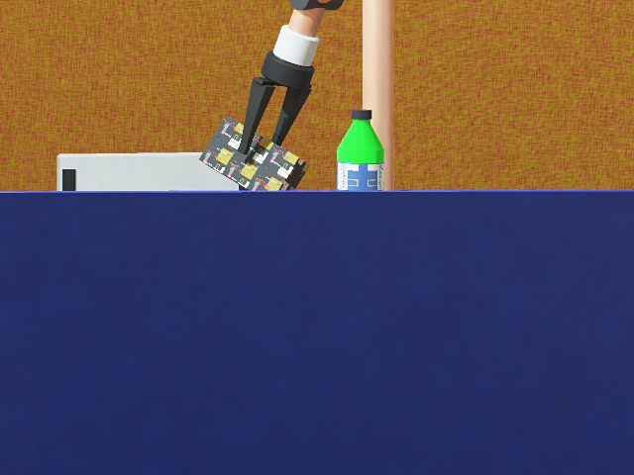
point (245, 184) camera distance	4.01 m
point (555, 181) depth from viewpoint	7.18 m
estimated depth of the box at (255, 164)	4.02 m
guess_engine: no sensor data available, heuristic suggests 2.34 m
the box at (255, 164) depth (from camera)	4.02 m
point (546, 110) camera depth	7.17 m
